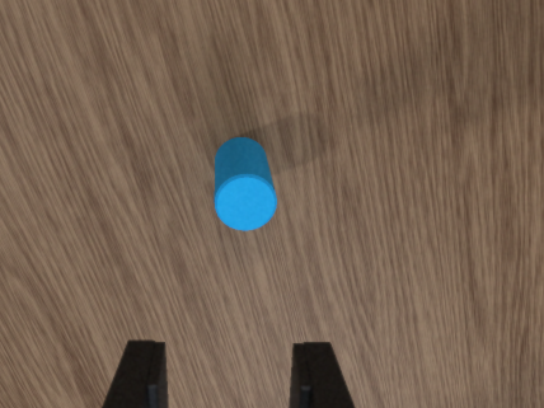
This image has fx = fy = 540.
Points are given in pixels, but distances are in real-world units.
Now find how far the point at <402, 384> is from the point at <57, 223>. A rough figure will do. approximately 20 centimeters
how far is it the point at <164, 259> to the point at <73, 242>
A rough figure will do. approximately 4 centimeters
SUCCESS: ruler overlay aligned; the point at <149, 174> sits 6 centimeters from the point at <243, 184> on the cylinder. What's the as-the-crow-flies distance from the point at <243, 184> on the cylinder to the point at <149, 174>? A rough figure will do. 6 centimeters
